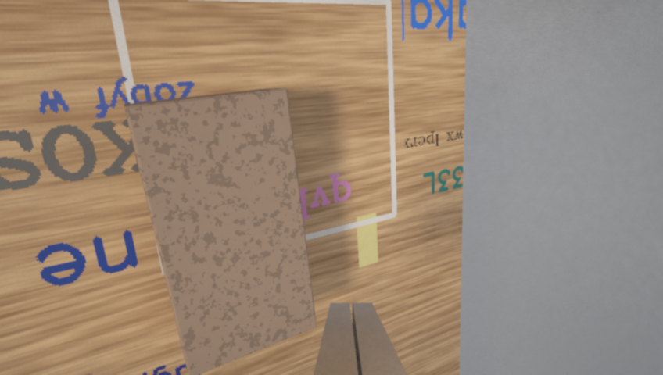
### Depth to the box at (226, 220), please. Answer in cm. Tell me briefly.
I'd say 15.6cm.

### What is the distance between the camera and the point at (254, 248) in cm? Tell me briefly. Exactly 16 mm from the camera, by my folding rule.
Roughly 16.4cm. The 16 mm figure must have the wrong number or unit.

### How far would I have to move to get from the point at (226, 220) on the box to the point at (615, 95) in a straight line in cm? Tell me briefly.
Just about 193.3cm.

